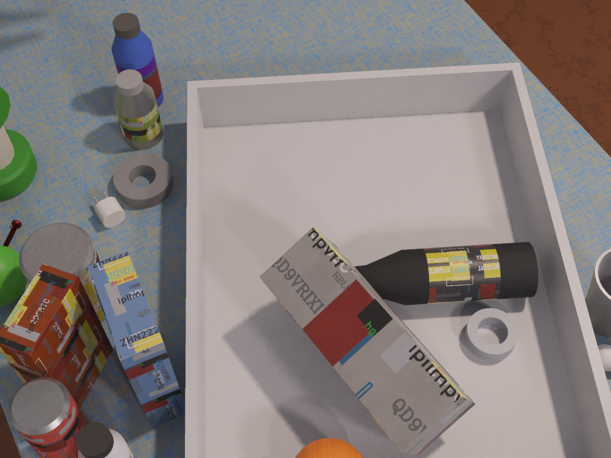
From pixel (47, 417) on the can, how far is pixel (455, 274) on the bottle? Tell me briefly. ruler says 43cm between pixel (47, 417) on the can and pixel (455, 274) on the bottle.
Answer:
Straight line: 43cm.
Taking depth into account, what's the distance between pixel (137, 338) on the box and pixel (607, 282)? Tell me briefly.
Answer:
Straight line: 51.2cm.
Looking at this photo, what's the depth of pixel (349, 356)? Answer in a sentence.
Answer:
The depth is 79.9cm.
